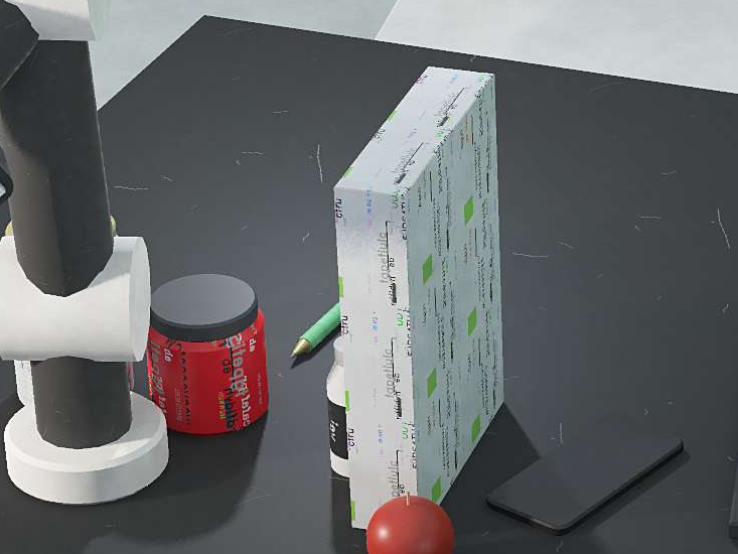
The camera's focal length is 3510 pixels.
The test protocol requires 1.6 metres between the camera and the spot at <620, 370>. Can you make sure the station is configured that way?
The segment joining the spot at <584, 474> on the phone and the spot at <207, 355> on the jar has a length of 0.3 metres.
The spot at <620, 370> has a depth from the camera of 2.7 metres.
